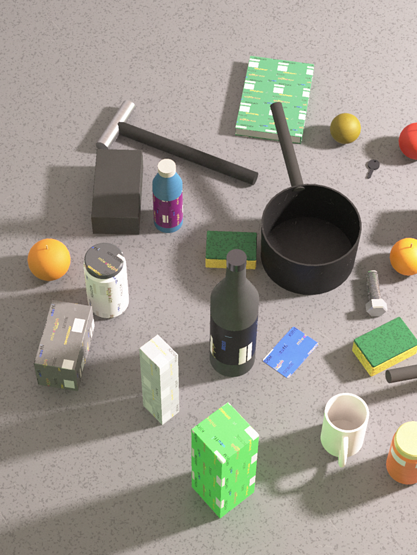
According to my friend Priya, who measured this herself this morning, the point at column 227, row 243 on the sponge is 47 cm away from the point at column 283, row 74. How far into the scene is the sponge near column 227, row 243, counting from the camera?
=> 273 cm
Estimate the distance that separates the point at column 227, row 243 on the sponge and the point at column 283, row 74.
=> 47 cm
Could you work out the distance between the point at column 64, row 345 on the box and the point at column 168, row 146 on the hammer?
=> 55 cm
